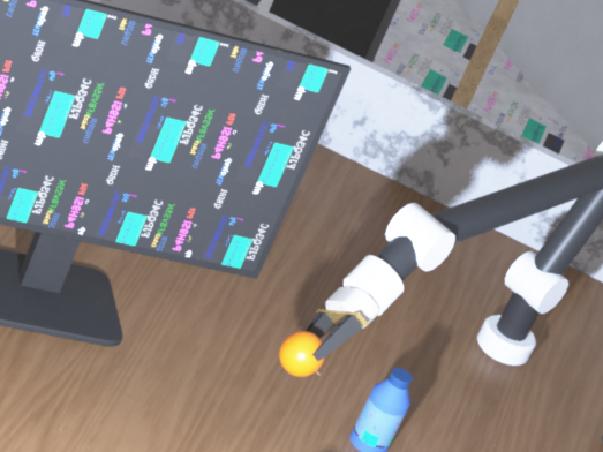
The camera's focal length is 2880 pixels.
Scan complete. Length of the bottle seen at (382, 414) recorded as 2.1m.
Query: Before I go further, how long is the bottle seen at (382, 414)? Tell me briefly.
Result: About 0.13m, going by the photo. Is 2.1m a typo?
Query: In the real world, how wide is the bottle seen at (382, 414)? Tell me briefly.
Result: Looks like 0.05m.
